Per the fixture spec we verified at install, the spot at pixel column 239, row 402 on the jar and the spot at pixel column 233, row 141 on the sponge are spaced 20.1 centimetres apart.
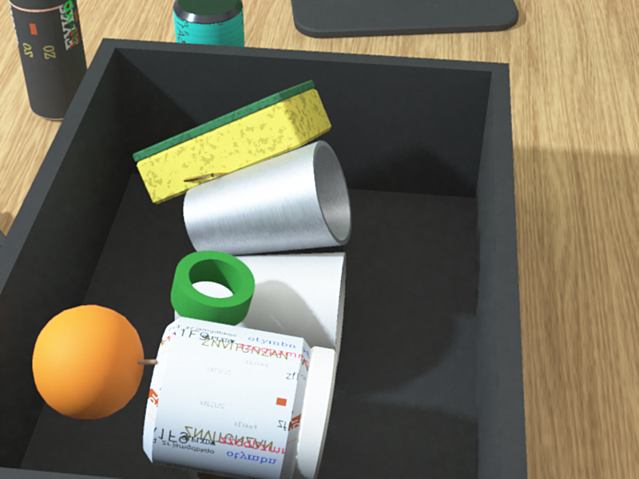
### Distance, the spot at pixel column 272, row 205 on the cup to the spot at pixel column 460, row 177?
I get 22.5 centimetres.

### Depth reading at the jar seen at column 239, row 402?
57 centimetres.

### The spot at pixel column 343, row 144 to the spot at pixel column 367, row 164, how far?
Straight line: 2.5 centimetres.

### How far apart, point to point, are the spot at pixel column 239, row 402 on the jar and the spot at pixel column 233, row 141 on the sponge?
No need to estimate: it's 20.1 centimetres.

